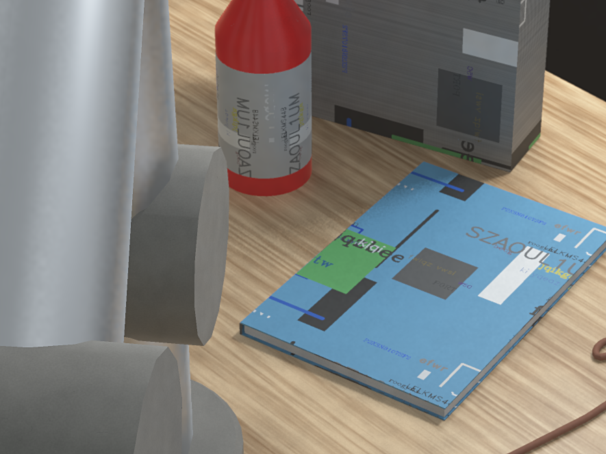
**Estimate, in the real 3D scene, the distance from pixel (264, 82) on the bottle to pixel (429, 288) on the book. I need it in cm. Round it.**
Roughly 18 cm.

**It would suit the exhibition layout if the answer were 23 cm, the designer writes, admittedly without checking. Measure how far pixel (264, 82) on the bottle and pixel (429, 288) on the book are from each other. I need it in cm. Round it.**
Roughly 18 cm.

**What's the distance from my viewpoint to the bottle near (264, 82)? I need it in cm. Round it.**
Roughly 139 cm.

